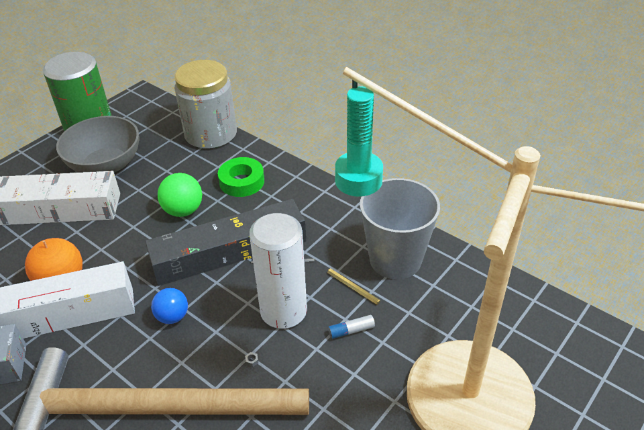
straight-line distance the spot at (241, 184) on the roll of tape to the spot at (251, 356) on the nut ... 0.265 m.
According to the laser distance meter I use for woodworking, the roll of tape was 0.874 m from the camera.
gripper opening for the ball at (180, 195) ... 0.053 m.
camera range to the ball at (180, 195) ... 0.821 m.
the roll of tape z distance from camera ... 0.874 m.
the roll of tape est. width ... 0.061 m.
